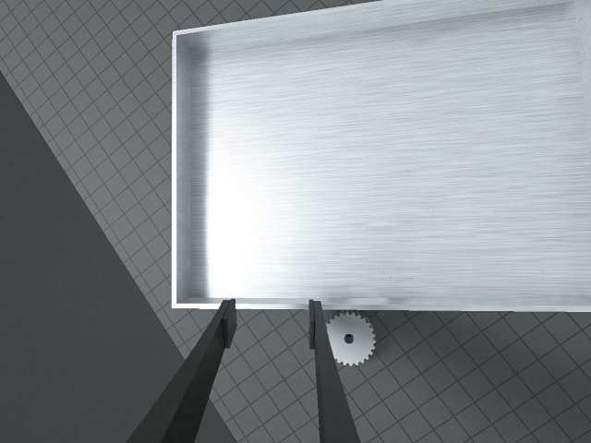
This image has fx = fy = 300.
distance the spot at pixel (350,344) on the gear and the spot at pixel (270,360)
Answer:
57 mm
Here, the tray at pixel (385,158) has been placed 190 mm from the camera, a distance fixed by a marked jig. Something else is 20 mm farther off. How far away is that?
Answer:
210 mm
